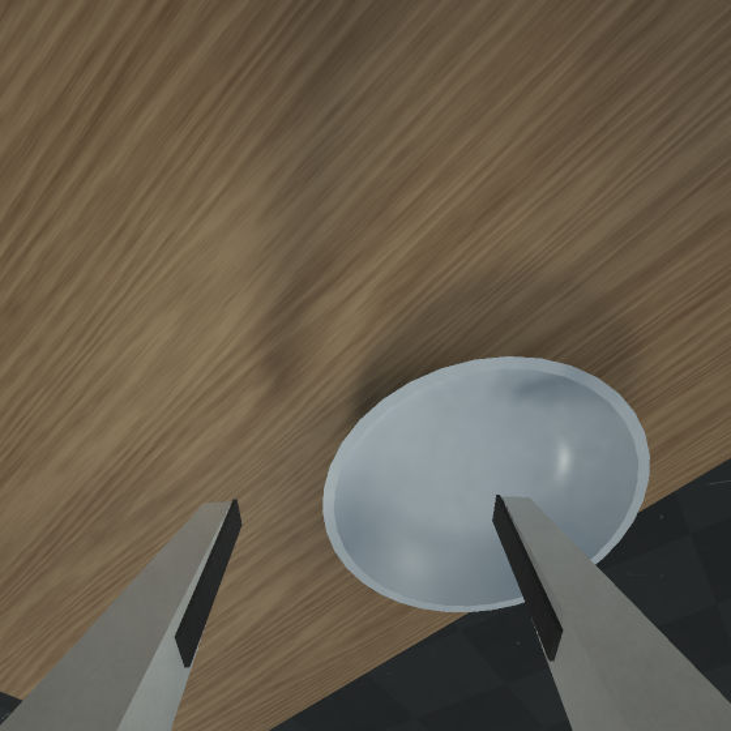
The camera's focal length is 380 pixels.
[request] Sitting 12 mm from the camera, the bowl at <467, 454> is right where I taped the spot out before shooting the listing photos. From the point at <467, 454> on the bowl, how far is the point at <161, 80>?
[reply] ~12.1 cm
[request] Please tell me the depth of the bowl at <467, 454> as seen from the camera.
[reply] About 11.7 cm, going by the photo. Is 12 mm a typo?
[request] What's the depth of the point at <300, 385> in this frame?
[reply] Maybe 11 cm.
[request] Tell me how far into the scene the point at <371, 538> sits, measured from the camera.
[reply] Its depth is about 11.9 cm.
